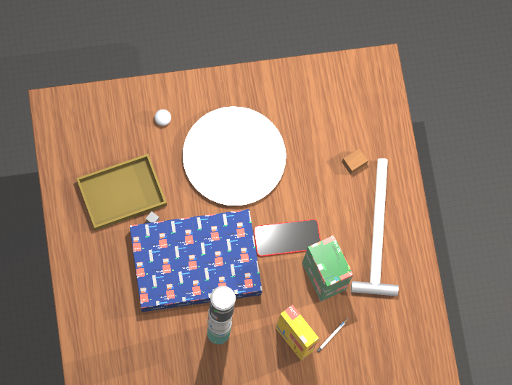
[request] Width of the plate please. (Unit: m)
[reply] 0.25 meters
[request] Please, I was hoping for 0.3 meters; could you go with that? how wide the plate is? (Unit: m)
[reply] 0.25 meters
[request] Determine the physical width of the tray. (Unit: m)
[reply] 0.18 meters
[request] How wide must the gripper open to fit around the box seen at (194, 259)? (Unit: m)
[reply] 0.28 meters
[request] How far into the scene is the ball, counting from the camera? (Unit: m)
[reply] 3.88 meters
